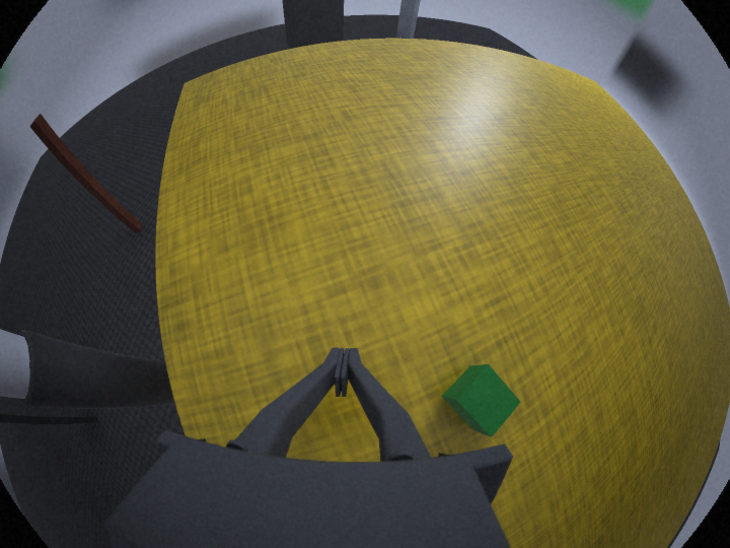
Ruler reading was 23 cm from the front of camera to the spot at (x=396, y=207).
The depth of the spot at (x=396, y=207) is 23 cm.
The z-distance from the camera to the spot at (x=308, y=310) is 19.2 cm.
